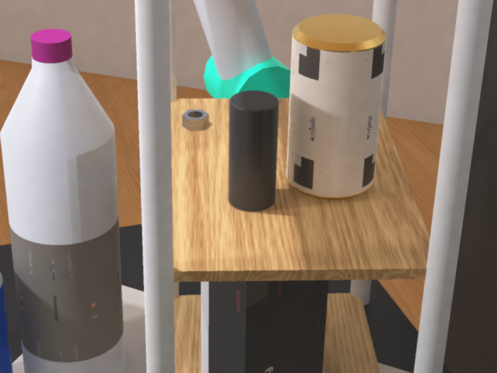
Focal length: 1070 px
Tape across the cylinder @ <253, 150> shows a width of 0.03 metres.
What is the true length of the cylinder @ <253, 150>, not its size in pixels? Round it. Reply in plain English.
0.08 metres.
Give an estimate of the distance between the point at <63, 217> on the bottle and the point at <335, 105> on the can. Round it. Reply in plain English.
0.21 metres
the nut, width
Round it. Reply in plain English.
0.02 metres wide.
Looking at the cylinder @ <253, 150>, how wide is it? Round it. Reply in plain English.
0.03 metres wide.
